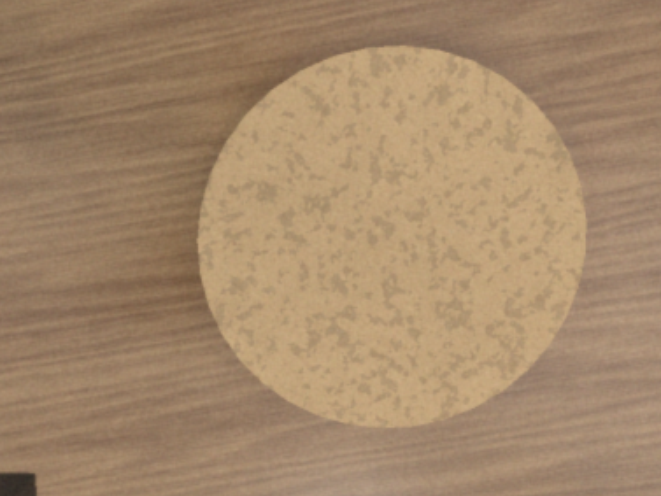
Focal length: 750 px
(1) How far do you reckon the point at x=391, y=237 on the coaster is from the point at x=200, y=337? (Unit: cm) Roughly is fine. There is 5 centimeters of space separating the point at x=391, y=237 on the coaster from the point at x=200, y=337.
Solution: 5 centimeters
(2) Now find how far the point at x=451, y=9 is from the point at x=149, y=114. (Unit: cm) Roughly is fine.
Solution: Approximately 7 centimeters
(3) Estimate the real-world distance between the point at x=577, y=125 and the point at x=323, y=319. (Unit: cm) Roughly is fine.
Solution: Approximately 7 centimeters
